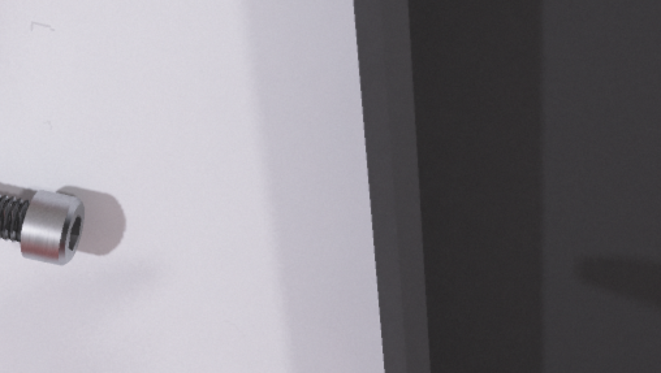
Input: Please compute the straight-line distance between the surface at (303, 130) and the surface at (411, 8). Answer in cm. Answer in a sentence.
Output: Between the surface at (303, 130) and the surface at (411, 8), the distance is 4.2 cm.
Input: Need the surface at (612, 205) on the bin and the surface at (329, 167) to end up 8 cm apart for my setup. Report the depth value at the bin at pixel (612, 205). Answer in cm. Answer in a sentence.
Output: The distance between the lens and the bin at pixel (612, 205) is 19.3 cm.
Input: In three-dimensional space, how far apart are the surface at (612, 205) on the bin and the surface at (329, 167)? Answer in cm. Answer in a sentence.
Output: A string stretched from the surface at (612, 205) on the bin to the surface at (329, 167) would measure 7.8 cm.
